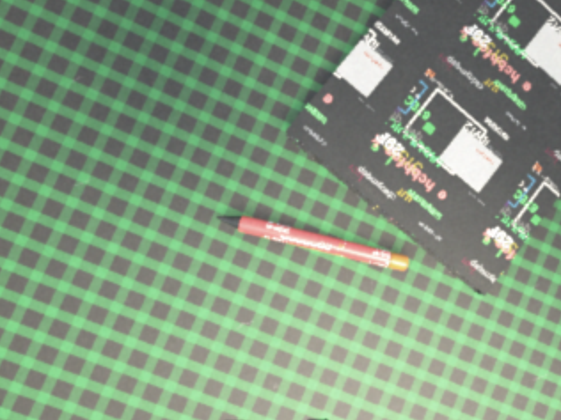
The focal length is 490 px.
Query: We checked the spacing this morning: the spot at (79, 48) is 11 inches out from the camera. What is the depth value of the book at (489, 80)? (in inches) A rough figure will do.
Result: 10
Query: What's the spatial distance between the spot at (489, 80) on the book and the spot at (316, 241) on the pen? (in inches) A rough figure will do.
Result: 5
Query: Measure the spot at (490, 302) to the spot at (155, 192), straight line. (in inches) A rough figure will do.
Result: 7
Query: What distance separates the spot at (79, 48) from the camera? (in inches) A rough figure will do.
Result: 11
